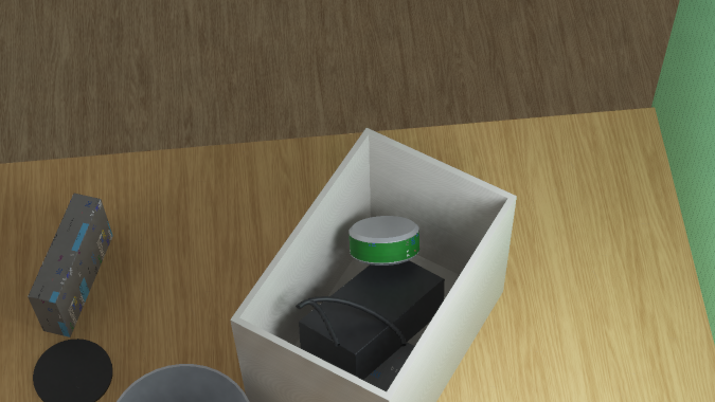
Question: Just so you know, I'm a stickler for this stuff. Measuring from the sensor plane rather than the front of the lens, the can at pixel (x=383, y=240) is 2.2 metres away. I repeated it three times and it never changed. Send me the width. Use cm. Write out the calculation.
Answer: Distance from the camera = 220.0 cm, as given
Edge pixels: (350, 240), (418, 240)
Size in the image = 418 − 350 = 68 px
Focal length ≈ 1390 px
Real size = distance from the camera × size in the image ÷ focal length = 220.0 × 68 ÷ 1390 = 10.8 cm
